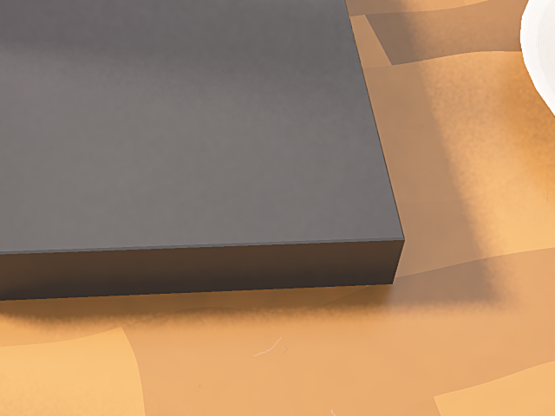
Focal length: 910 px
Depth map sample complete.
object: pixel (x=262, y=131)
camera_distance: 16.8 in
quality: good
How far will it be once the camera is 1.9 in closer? 14.9 in
